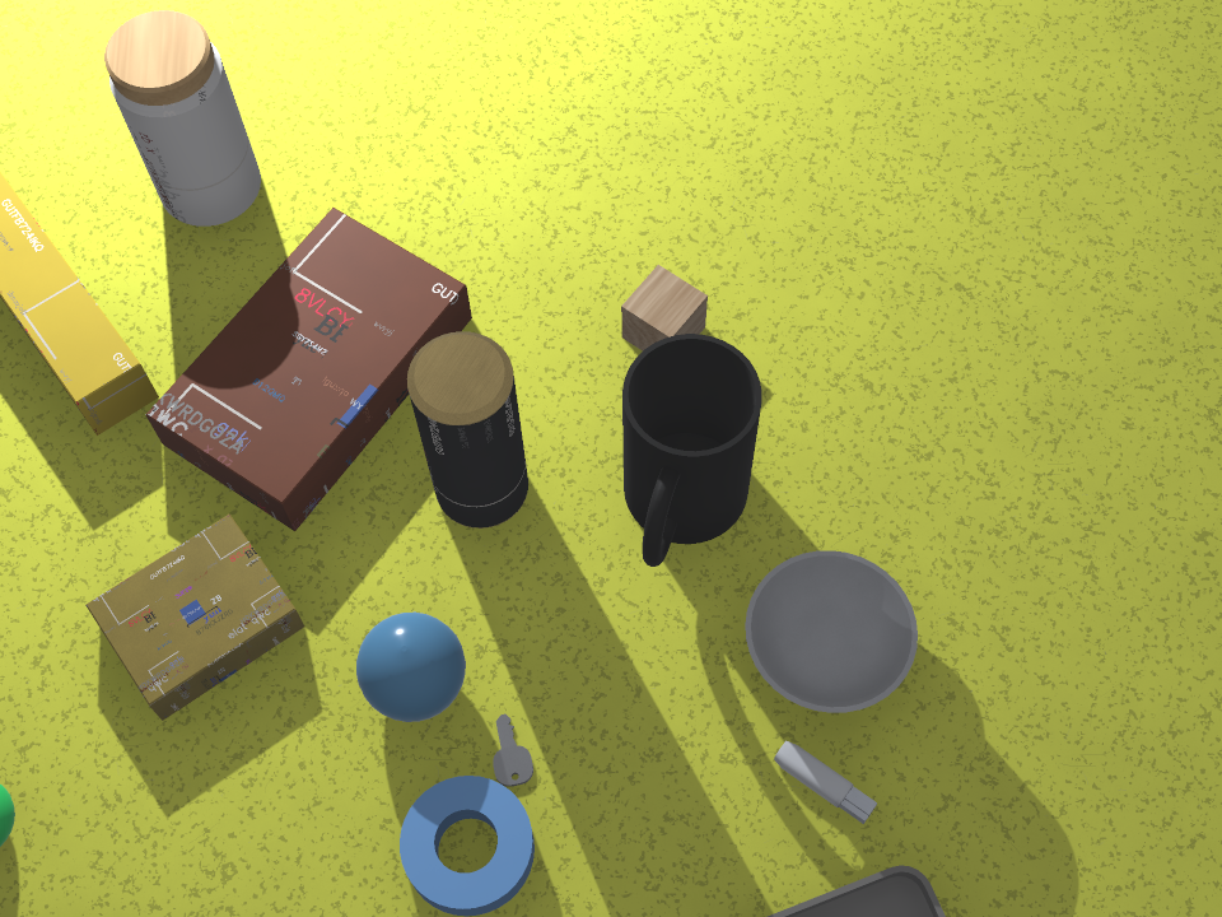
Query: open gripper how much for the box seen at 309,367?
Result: ~0.105 metres
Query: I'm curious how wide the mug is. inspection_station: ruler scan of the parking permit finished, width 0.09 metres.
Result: ~0.067 metres
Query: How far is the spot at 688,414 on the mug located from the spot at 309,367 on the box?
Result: ~0.215 metres
